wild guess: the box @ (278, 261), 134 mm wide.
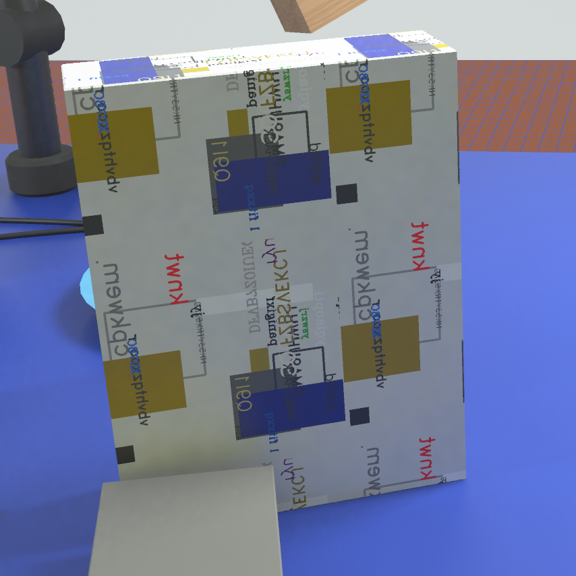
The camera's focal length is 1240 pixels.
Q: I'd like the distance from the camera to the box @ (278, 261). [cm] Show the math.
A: Physical span ~ 17.9 cm
Opposite edges: (93, 295), (461, 260)
Span in pixels = sqrt((461 - 93)**2 + (295 - 260)**2) = 370 px
Depth = focal length * physical span / span in pixels = 1240 * 17.9 / 370 = 60.0 cm
